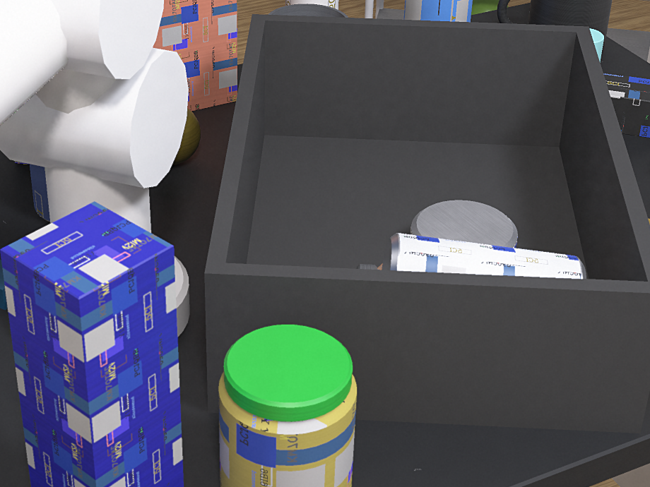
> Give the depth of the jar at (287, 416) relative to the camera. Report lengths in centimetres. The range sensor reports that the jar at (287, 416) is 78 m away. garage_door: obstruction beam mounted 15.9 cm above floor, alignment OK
Roughly 77.9 cm. The 78 m figure must have the wrong number or unit.
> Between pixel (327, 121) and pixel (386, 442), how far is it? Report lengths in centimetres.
I get 41.3 cm.
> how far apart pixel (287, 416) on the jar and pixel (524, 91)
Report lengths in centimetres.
53.4 cm or so.
